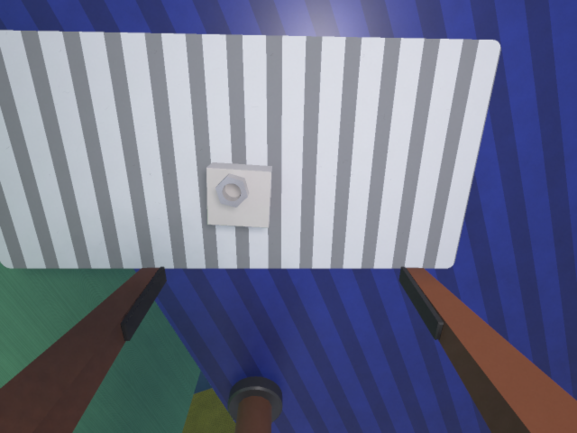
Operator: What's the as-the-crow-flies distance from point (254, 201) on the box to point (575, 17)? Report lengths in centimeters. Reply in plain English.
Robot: That's roughly 41.4 centimetres.
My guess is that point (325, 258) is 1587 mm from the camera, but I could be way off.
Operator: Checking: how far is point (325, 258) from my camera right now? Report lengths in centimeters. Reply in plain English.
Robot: Looks like 43.9 centimetres.
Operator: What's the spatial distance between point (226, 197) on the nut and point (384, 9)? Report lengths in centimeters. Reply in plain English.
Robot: I'd say 26.9 centimetres.
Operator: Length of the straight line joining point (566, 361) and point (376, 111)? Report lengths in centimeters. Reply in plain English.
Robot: Around 53 centimetres.
